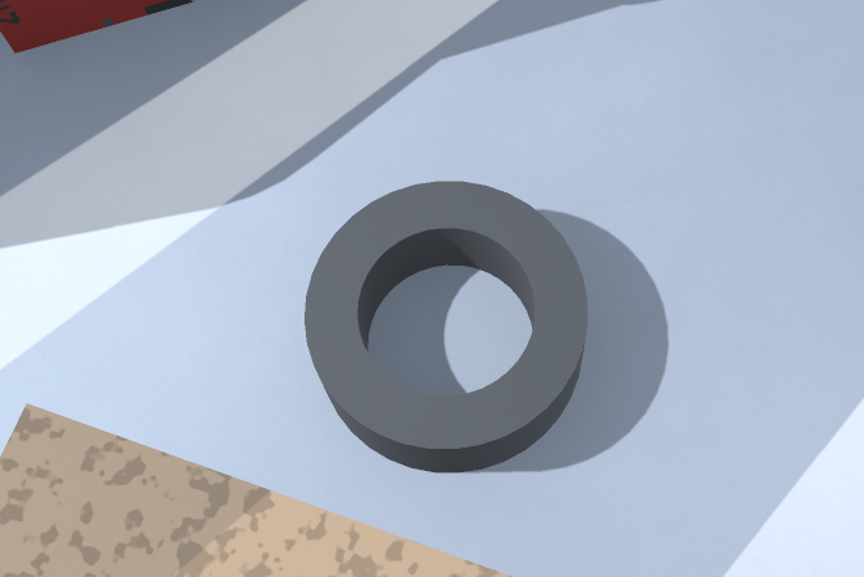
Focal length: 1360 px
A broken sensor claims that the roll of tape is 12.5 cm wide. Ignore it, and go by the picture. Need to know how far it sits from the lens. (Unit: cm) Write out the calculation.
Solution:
Physical size ≈ 5.1 cm
Endpoints: (306, 305), (584, 347)
Size in pixels = √((584 − 306)² + (347 − 305)²) = 281 px
Distance from the camera = focal length × physical size / size in pixels = 1360 × 5.1 / 281 = 24.7 cm
